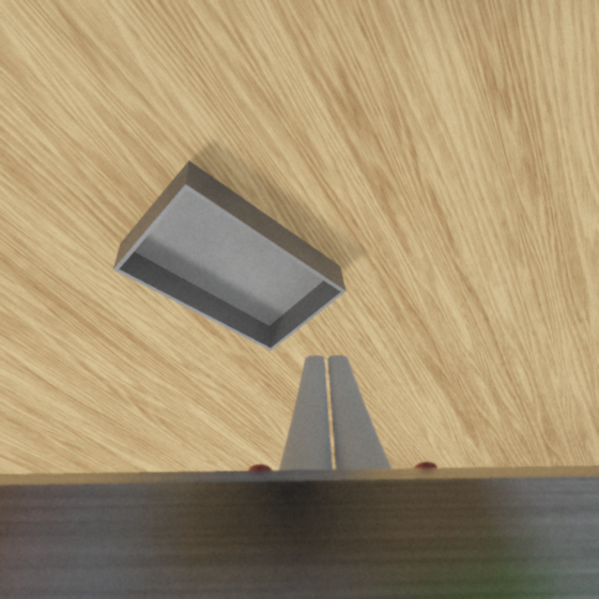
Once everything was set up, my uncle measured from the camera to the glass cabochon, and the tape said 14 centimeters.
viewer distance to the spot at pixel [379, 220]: 28 centimeters
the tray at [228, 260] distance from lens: 28.6 centimeters
